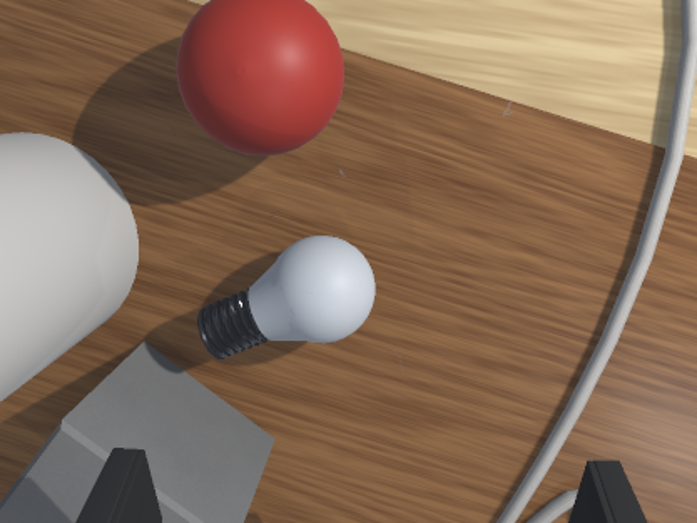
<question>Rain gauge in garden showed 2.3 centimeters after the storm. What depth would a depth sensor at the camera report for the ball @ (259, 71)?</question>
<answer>14.5 centimeters</answer>
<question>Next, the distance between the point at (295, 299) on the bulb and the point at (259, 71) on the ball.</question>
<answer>6 centimeters</answer>
